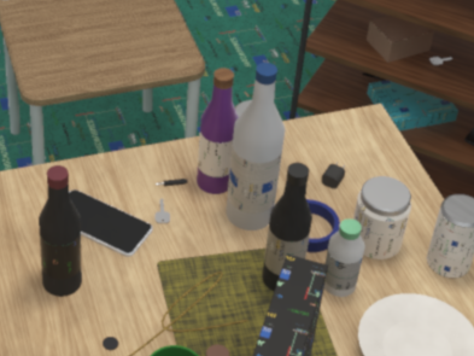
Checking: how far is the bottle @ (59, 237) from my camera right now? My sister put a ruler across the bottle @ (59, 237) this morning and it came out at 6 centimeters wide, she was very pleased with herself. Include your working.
True size ≈ 6.0 cm, as given
Opposite edges: (40, 231), (80, 230)
Size in the image = √((80 - 40)² + (231 - 230)²) = 40 px
Focal length ≈ 1130 px
Depth = focal length · true size / size in the image = 1130 · 6.0 / 40 = 169.5 cm
